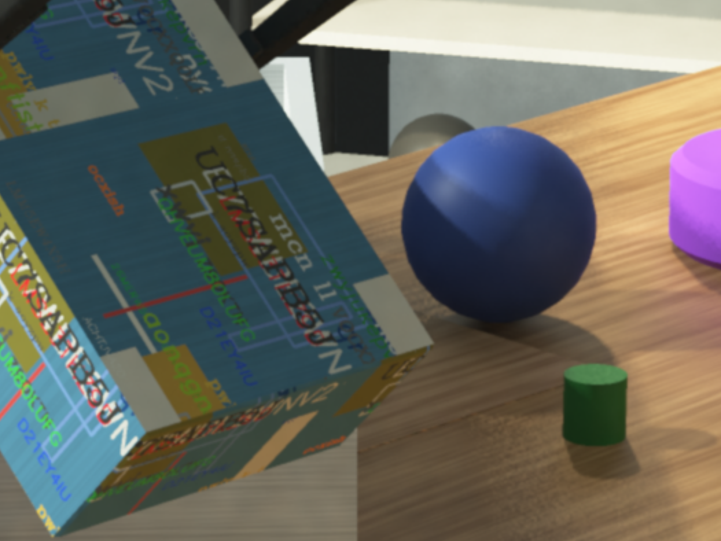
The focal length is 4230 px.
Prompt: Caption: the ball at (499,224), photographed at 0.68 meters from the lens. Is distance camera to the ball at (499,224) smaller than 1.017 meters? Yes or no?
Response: Yes.

